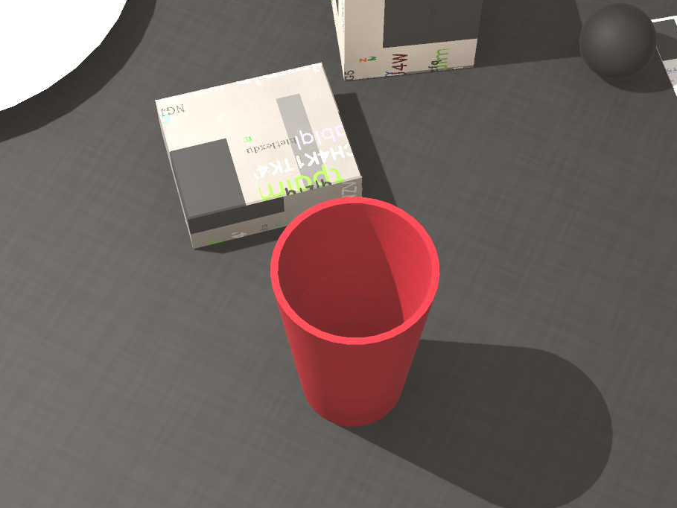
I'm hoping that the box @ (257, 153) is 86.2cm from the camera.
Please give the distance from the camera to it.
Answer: 65.9cm
